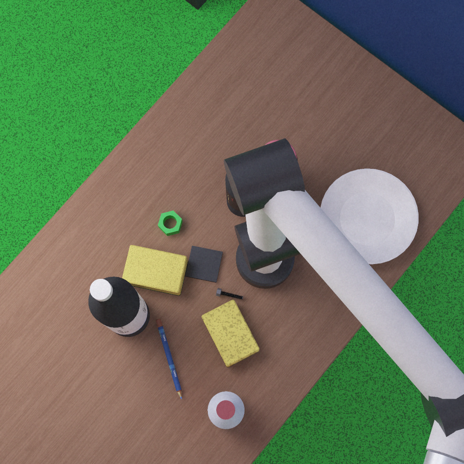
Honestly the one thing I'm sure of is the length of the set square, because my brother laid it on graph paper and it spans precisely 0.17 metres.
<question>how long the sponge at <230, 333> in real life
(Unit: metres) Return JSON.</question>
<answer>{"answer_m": 0.1}</answer>
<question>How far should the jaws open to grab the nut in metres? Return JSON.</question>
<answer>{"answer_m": 0.04}</answer>
